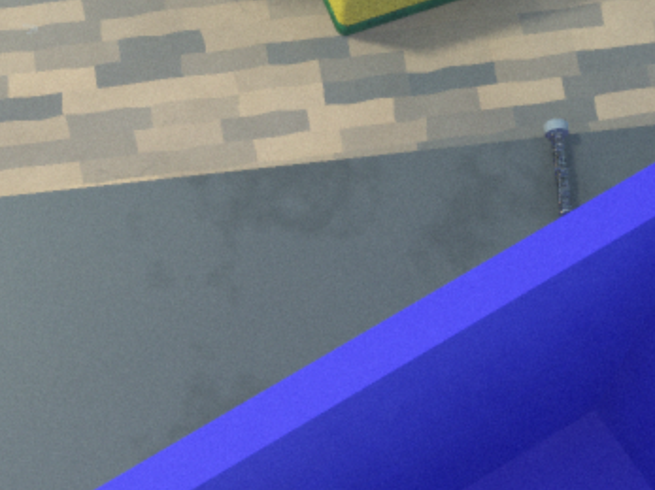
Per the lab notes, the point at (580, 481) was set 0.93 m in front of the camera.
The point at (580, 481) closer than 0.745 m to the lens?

No

